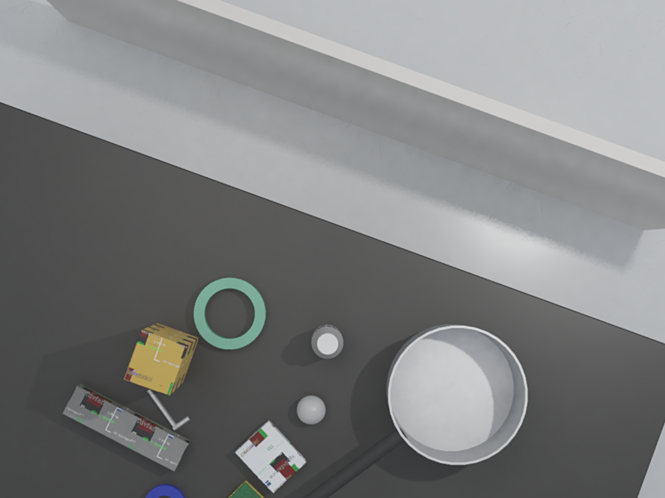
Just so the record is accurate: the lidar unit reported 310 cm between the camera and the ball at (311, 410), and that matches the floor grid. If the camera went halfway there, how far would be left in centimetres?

155

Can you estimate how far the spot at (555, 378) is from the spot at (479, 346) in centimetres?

16

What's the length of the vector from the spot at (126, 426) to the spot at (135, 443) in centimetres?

4

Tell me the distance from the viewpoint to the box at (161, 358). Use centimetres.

286

